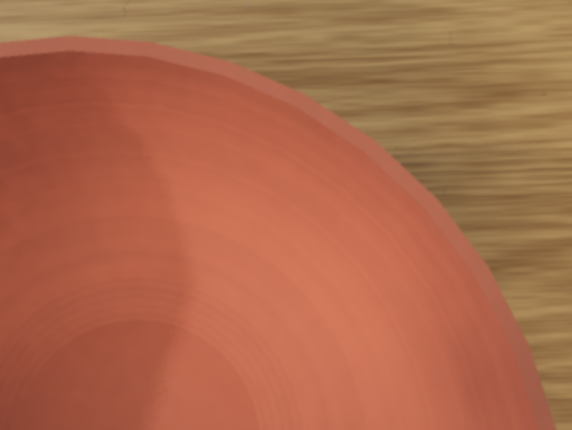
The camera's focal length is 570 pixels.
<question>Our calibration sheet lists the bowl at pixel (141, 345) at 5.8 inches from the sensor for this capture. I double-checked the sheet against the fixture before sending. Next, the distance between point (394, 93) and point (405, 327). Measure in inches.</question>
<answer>2.9 inches.</answer>
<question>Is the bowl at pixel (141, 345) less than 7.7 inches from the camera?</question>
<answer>Yes.</answer>
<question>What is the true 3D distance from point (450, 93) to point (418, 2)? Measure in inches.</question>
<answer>1.1 inches.</answer>
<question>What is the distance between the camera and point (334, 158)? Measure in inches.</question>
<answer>4.2 inches.</answer>
